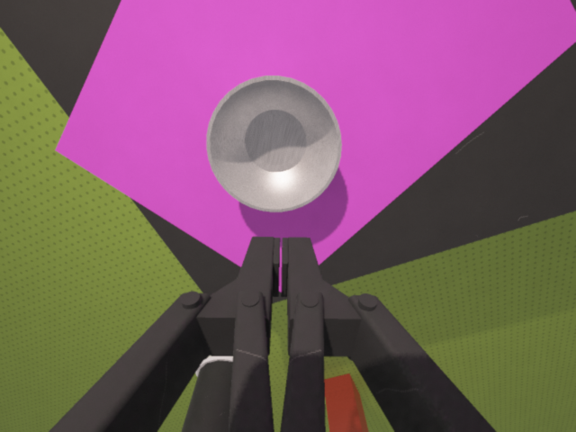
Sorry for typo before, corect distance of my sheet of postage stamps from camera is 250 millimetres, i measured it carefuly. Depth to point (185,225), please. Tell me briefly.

I'd estimate 301 millimetres.

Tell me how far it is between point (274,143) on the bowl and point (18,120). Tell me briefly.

Approximately 1314 millimetres.

